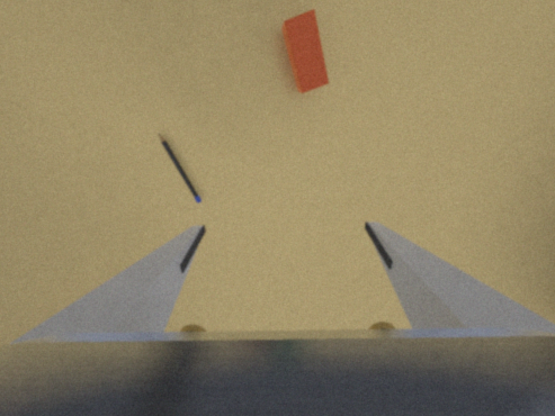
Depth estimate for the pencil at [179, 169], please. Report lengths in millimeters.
344 mm
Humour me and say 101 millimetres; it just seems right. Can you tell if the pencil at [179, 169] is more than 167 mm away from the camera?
yes
